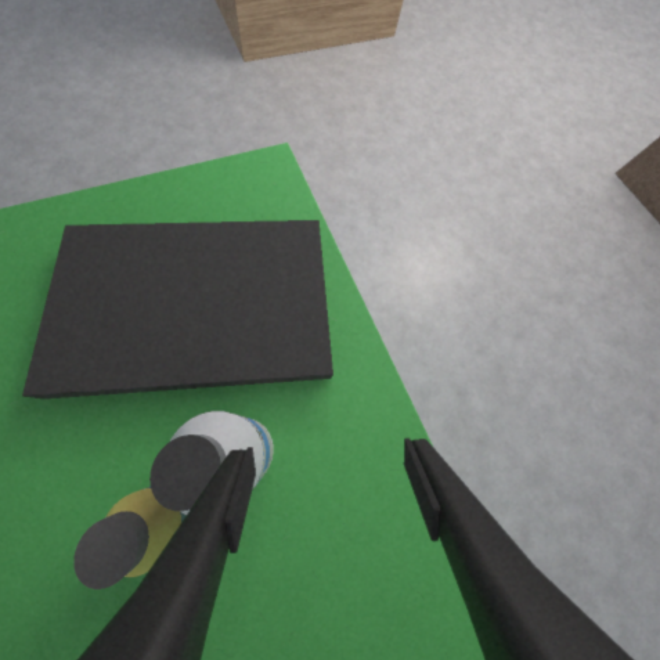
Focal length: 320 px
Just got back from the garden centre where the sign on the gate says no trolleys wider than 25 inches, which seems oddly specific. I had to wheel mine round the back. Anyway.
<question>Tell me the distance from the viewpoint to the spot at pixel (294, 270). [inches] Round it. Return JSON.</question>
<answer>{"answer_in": 12}</answer>
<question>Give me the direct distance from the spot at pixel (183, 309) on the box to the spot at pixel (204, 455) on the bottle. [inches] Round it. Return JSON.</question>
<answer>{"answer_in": 7}</answer>
